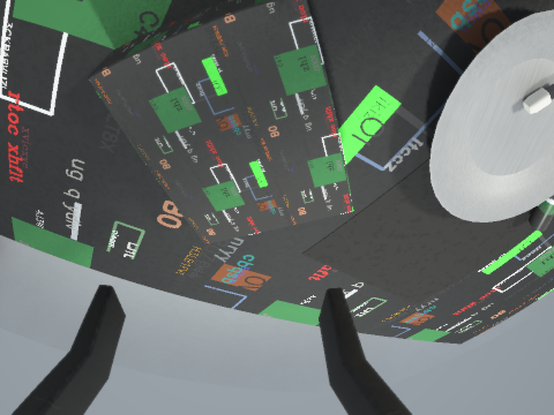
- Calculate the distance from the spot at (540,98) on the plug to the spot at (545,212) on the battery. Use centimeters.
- 15.2cm
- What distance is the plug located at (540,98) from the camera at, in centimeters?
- 18cm
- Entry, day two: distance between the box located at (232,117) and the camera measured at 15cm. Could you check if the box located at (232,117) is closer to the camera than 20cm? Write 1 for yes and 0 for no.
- 1
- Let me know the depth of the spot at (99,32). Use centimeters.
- 14.4cm
